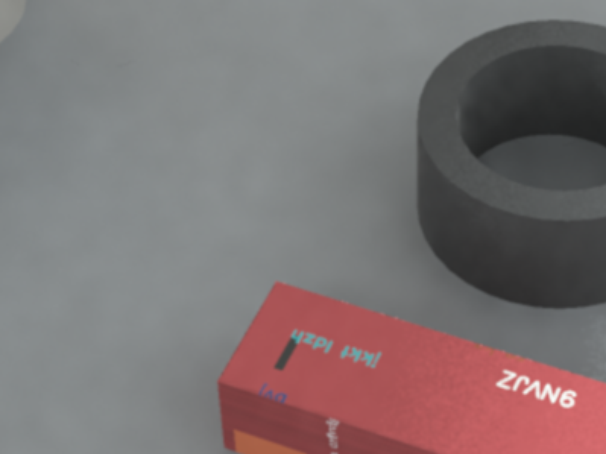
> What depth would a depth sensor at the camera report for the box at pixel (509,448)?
28.3 in
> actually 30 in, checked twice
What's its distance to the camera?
30 in
